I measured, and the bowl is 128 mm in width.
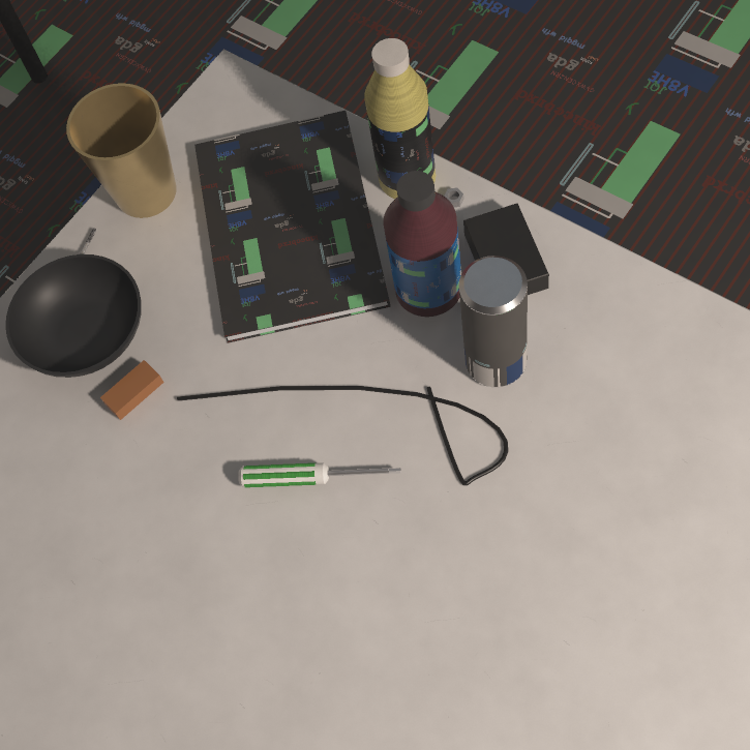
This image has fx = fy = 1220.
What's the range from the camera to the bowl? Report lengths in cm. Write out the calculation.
True span ≈ 12.8 cm (from the question)
Edges: (6, 316), (140, 316)
Apparent span = 140 - 6 = 134 px
Distance from the camera = focal length · true span / apparent span = 1220 · 12.8 / 134 = 116.5 cm
